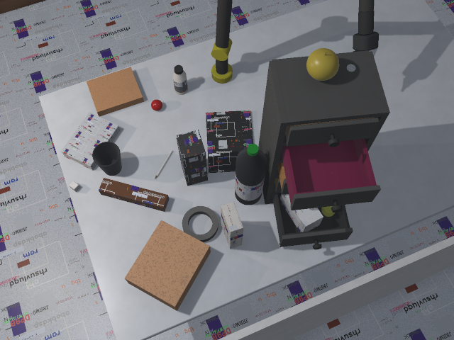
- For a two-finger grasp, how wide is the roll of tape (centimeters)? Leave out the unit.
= 11
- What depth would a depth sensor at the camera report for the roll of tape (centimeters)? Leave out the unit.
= 160
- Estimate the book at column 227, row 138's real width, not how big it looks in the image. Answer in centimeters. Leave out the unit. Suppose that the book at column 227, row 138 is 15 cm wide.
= 15
